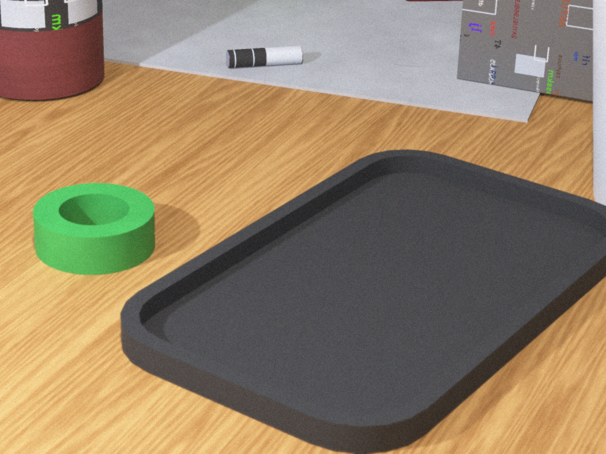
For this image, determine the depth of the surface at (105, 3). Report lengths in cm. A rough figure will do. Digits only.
101
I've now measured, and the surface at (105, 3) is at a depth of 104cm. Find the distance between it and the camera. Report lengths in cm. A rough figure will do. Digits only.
104
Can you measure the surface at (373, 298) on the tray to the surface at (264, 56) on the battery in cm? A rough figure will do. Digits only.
28
